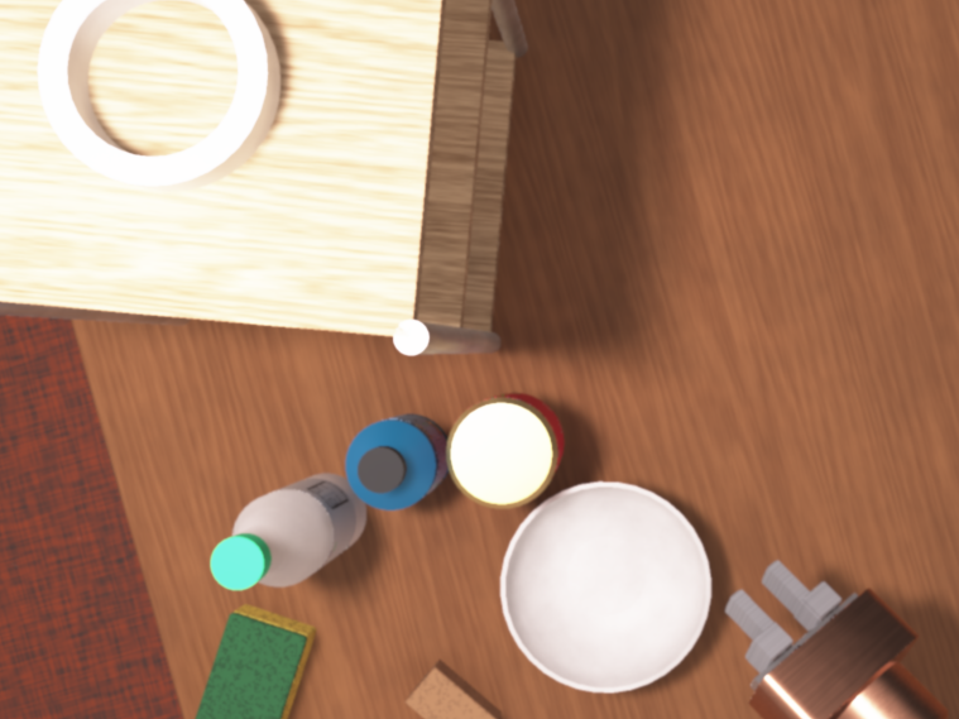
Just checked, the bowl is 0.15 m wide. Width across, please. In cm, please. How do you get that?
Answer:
Physical size ≈ 15.0 cm (from the question)
So the width is 15.0 cm.
